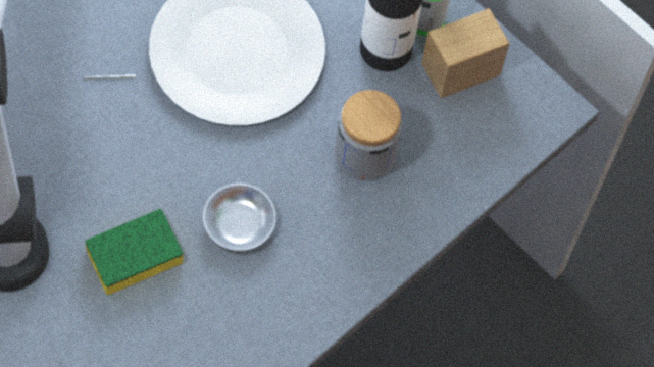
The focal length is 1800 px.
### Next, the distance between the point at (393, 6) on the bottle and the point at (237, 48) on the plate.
0.28 metres.

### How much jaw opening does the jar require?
0.08 metres.

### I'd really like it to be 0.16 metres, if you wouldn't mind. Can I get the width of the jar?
0.08 metres.

